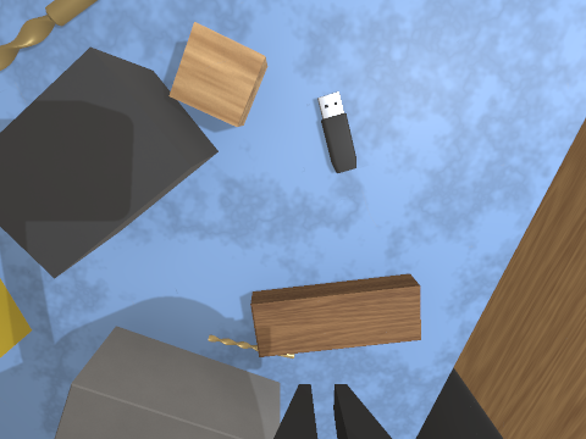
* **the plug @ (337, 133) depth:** 201 millimetres.
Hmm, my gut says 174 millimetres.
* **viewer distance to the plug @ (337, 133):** 201 millimetres.
